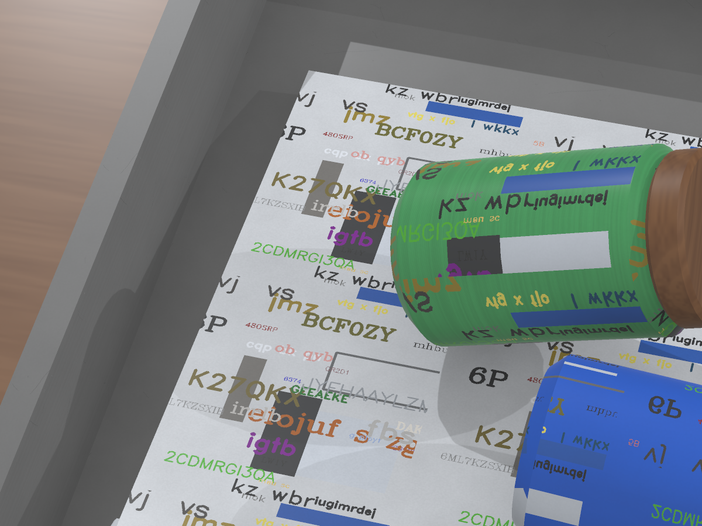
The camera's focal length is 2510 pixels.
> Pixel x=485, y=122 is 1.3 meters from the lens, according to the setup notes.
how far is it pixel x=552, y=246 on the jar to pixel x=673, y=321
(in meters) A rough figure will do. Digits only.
0.06
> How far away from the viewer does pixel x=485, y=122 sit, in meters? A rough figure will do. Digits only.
1.3
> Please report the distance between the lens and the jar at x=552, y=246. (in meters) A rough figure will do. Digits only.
1.1
